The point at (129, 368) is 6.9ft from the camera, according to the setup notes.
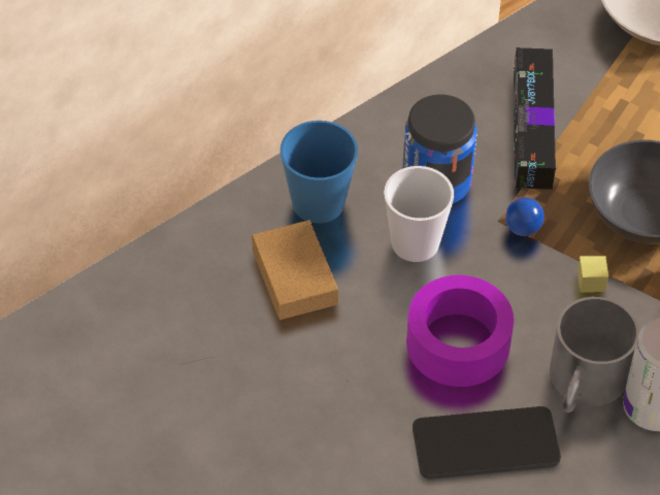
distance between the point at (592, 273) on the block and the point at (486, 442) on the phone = 0.8ft
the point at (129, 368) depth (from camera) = 6.9ft
